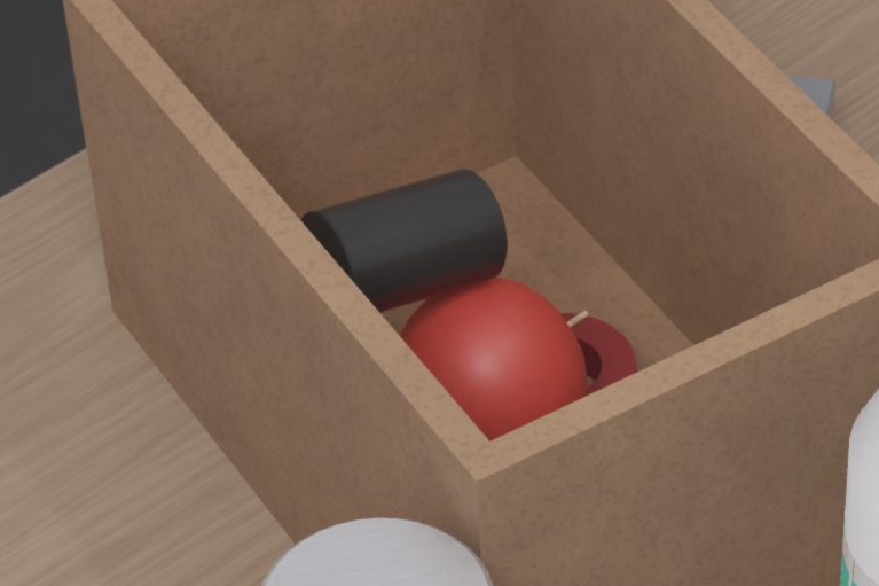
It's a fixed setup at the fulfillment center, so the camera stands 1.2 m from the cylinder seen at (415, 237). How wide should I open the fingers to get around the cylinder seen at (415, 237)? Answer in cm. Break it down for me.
Distance from the camera ≈ 120.0 cm (from the question)
Opposite edges: (393, 188), (424, 299)
Apparent size = √((424 − 393)² + (299 − 188)²) = 115 px
Focal length ≈ 3390 px
Real size = distance from the camera × apparent size / focal length = 120.0 × 115 / 3390 = 4.1 cm
